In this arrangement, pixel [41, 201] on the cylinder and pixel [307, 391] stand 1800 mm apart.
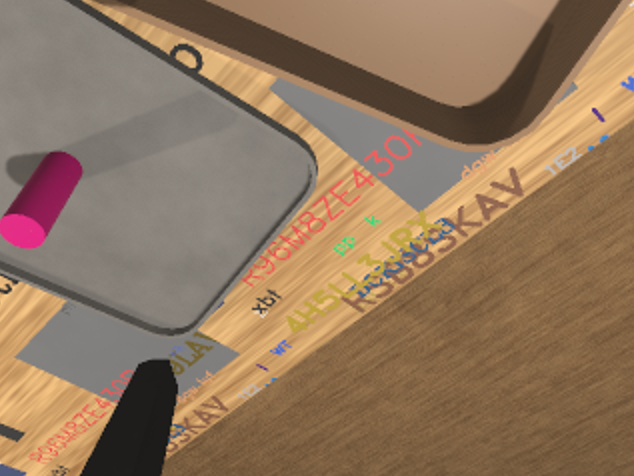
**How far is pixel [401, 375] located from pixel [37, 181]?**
about 1780 mm

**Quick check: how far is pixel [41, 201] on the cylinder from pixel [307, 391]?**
1800 mm

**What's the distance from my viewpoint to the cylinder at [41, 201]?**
about 495 mm

